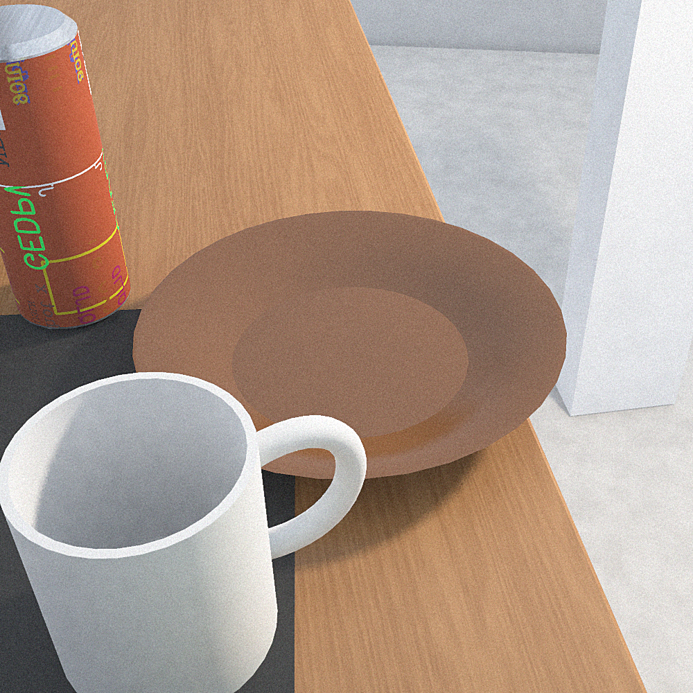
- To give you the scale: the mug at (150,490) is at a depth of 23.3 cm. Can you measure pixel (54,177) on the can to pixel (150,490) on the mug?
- approx. 10.6 cm
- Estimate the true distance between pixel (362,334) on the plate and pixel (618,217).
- approx. 80.8 cm
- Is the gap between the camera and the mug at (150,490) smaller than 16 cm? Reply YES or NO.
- NO
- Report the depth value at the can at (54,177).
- approx. 28.1 cm
